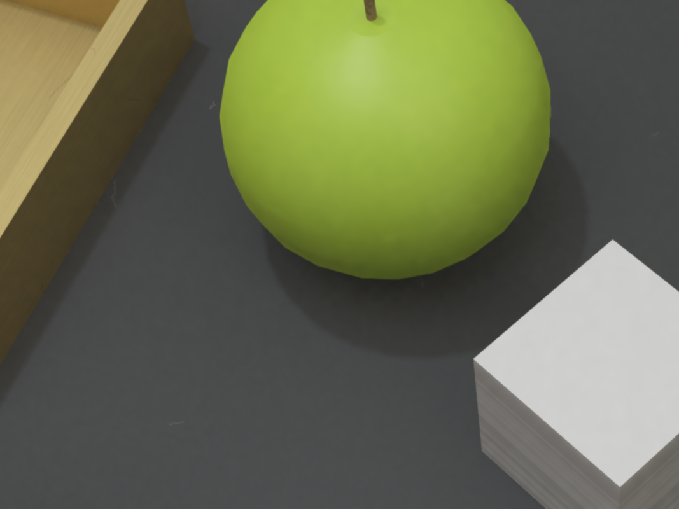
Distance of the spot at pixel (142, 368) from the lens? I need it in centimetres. 46.8 cm
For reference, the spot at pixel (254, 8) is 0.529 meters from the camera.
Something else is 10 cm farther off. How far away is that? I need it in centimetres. 62.9 cm
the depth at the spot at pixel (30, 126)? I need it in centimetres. 51 cm
